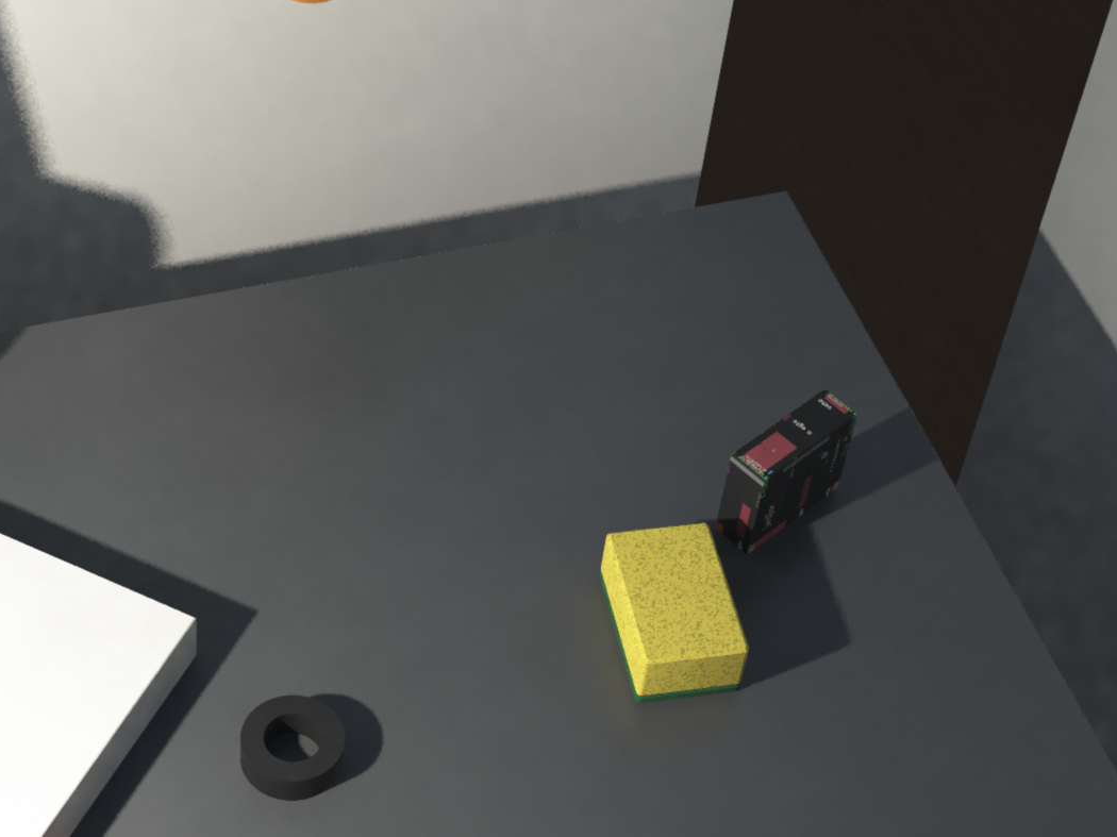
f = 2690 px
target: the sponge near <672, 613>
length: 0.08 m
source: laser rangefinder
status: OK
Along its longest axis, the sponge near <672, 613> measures 0.08 m.
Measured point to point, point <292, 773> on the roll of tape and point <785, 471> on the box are 0.27 m apart.
